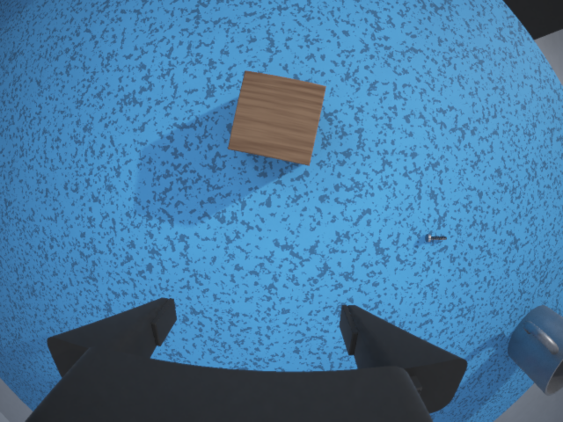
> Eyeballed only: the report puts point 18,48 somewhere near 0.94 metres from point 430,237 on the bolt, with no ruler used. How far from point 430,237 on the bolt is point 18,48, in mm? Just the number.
475
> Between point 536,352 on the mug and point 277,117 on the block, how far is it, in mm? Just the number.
351
